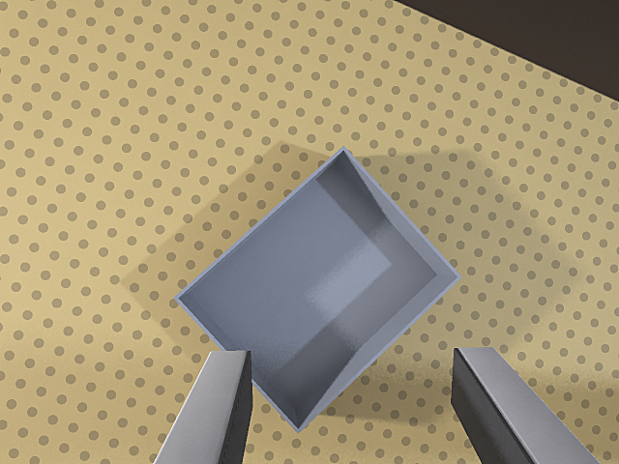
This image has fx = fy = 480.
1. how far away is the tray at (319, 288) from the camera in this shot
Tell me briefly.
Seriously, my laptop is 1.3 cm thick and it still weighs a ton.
32.9 cm.
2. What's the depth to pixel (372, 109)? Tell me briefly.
34.1 cm.
